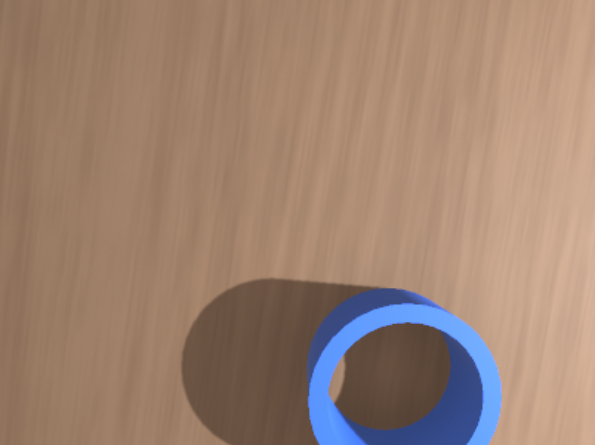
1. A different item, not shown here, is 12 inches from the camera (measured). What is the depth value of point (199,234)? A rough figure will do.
10 inches
